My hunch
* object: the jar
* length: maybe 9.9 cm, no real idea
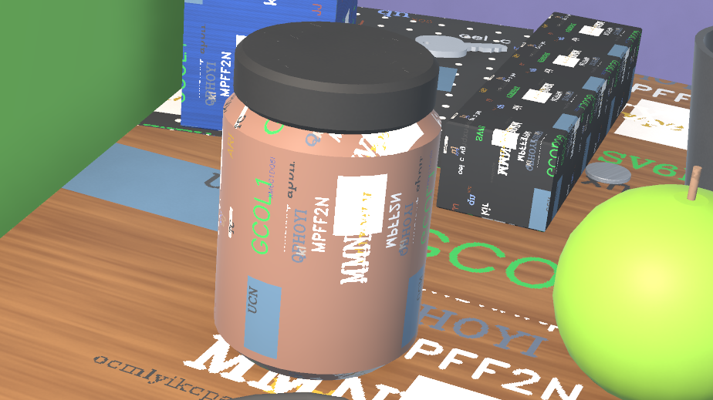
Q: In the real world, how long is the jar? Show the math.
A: Depth ≈ 42.3 cm
Opposite edges: (320, 379), (336, 22)
Apparent span = √((336 − 320)² + (379 − 22)²) = 357 px
Focal length ≈ 1390 px
Actual span = depth × apparent span ÷ focal length = 42.3 × 357 ÷ 1390 = 10.9 cm
